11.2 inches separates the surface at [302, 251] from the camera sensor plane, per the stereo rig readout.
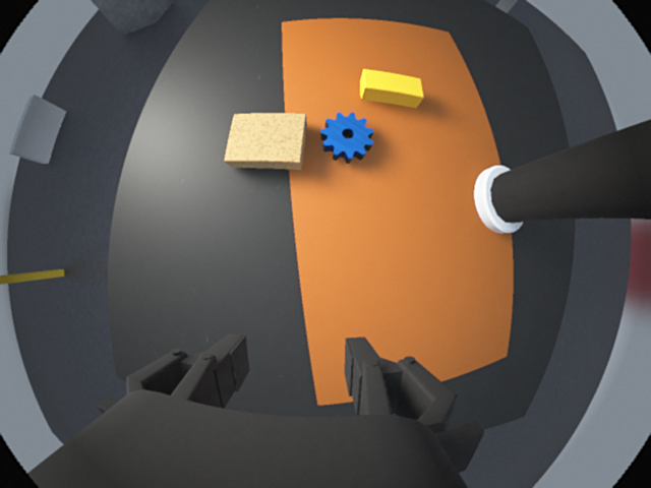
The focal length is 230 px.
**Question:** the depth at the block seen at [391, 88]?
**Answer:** 10 inches

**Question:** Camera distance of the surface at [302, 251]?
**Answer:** 11.2 inches

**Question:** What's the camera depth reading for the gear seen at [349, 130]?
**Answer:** 10.7 inches

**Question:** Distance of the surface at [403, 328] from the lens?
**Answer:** 11.3 inches

